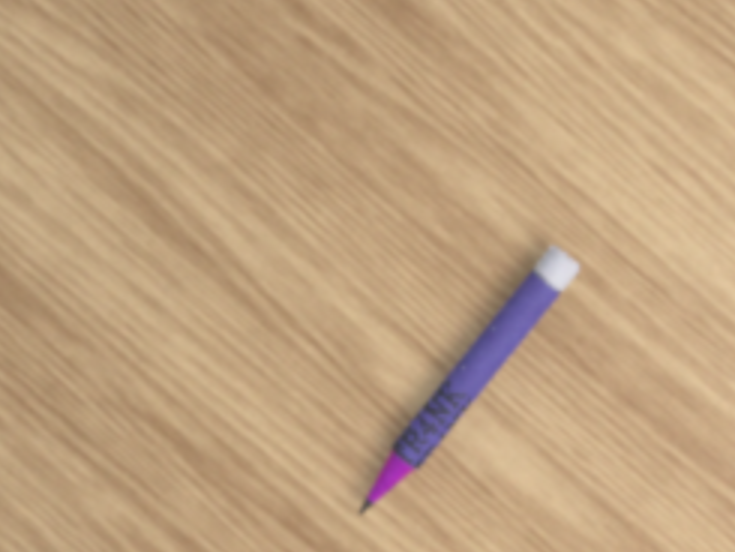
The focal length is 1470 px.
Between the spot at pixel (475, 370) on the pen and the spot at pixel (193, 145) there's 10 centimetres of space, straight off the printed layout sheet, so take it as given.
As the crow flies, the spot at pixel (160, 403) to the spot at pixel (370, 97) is 10 centimetres.
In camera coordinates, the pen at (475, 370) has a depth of 39 centimetres.
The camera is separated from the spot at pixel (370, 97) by 40 centimetres.
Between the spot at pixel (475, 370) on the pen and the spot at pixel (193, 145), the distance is 10 centimetres.
